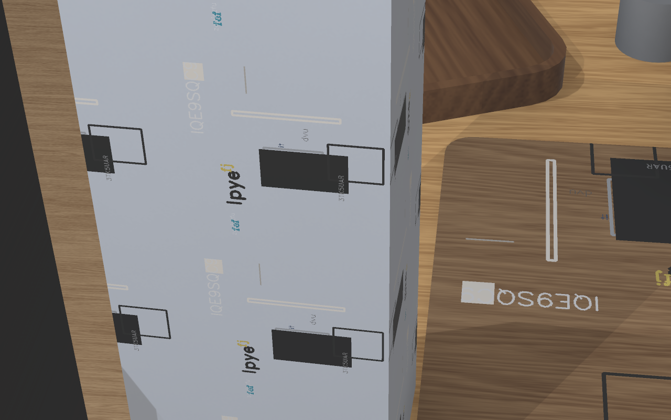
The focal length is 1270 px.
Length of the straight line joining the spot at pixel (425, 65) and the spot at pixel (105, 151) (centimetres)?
31.8 cm
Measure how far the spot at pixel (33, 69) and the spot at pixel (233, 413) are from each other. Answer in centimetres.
201.5 cm
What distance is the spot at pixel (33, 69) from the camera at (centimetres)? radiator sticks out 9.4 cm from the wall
228.4 cm
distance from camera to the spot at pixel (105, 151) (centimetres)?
31 cm
